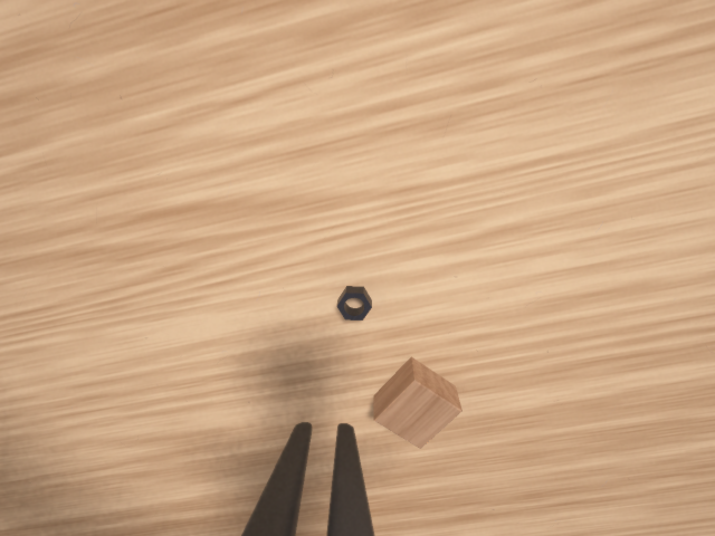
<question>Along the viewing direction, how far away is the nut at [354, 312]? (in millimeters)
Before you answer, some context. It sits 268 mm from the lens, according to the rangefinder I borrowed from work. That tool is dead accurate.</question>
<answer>268 mm.</answer>
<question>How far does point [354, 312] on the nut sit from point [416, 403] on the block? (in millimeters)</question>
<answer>Approx. 71 mm.</answer>
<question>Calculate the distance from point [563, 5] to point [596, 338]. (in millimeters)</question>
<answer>Approx. 197 mm.</answer>
